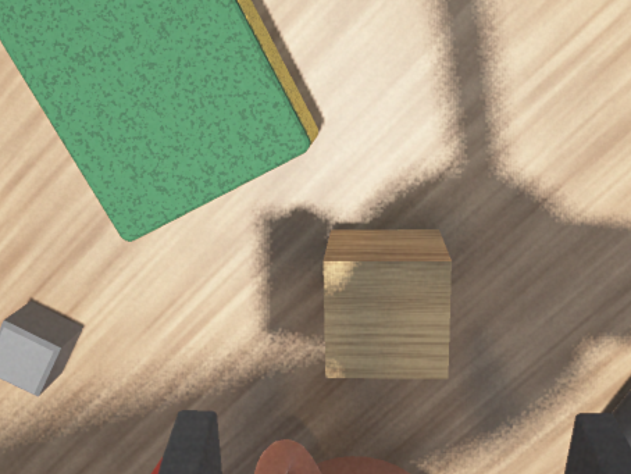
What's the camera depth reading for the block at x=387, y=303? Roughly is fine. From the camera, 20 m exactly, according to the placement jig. That 20 m doesn't fit this picture. I'd estimate 20 cm.
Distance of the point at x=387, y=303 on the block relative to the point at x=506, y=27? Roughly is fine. 10 cm
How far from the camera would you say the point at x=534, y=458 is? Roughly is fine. 26 cm
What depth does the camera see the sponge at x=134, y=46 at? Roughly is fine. 19 cm
